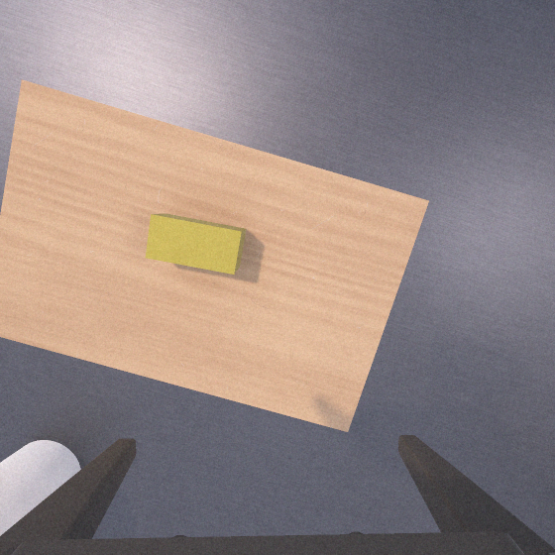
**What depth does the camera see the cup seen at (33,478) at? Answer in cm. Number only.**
30.1

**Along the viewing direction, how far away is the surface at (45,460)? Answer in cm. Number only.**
32.4

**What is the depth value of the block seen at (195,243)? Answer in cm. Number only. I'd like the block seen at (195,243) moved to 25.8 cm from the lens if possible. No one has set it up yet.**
27.9

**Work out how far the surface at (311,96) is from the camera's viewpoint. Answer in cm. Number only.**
29.6

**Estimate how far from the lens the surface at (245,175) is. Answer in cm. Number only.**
30.6

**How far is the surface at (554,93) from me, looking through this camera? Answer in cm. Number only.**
29.3

